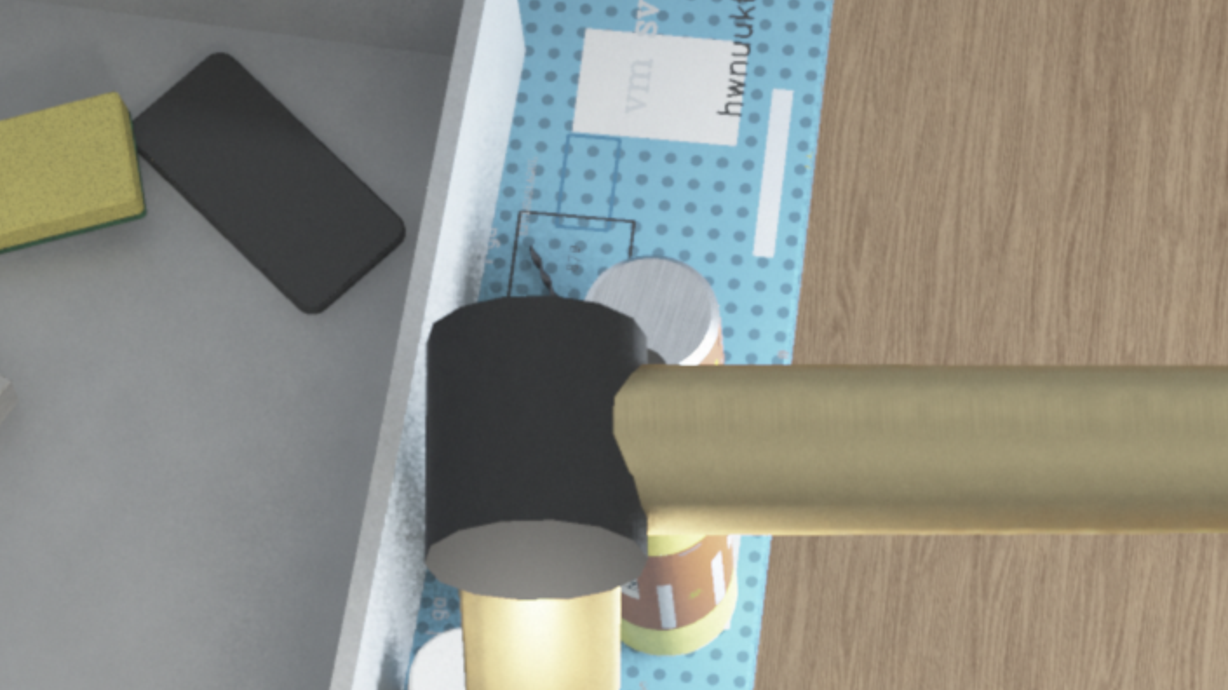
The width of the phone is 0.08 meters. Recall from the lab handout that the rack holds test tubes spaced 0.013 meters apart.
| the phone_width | 0.08 meters |
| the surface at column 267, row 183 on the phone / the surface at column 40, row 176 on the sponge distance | 0.13 meters |
